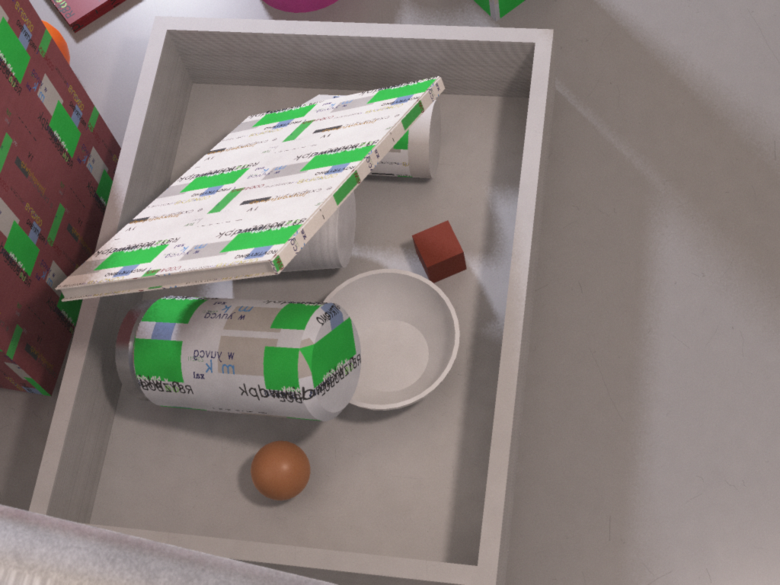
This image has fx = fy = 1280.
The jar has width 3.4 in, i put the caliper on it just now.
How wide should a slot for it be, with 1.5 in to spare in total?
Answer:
Going by the figure you gave, it's 4.9 in.
